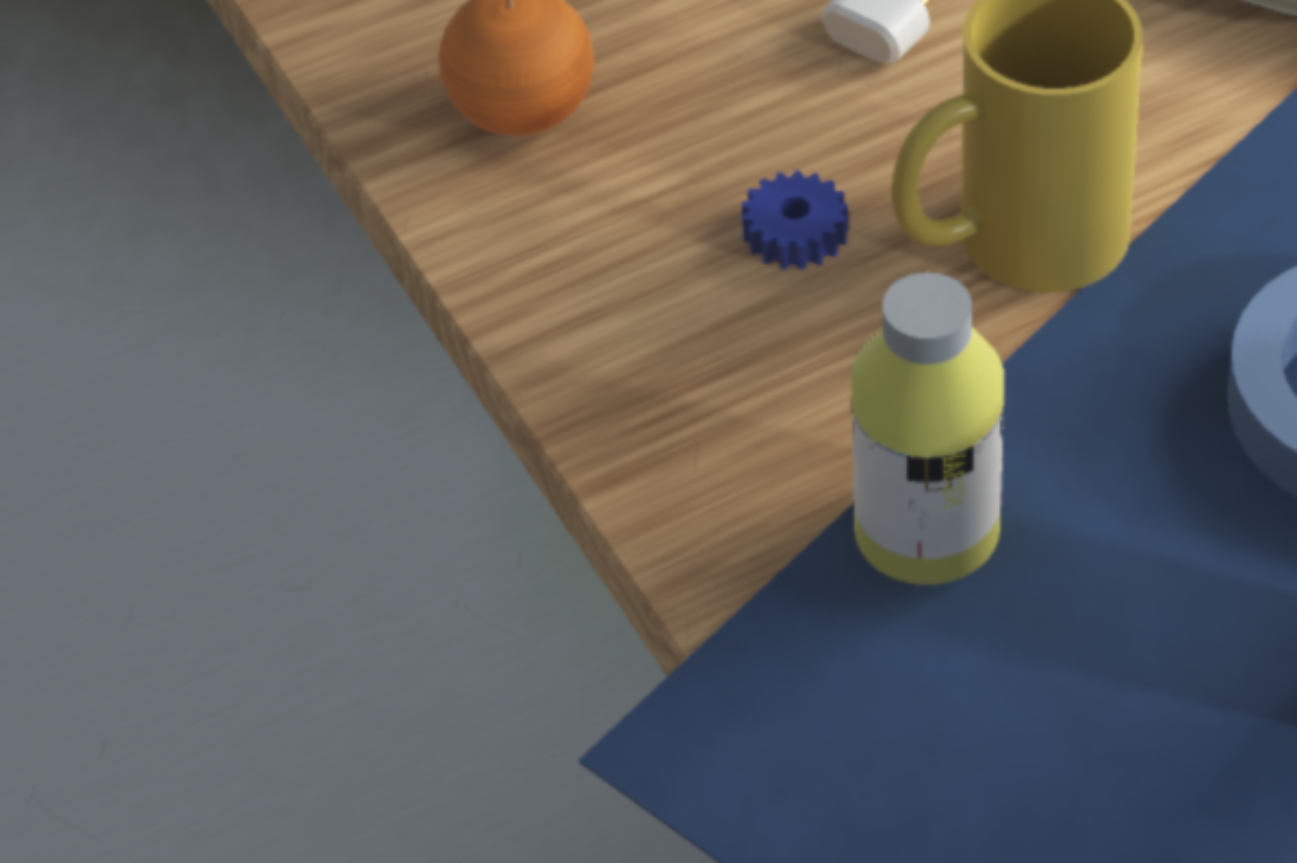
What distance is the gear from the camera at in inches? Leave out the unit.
49.9
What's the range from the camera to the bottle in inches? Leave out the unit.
43.3
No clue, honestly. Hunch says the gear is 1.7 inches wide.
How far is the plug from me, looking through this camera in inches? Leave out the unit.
52.6
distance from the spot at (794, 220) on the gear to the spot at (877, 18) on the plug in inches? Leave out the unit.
4.4
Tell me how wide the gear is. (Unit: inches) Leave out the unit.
1.6
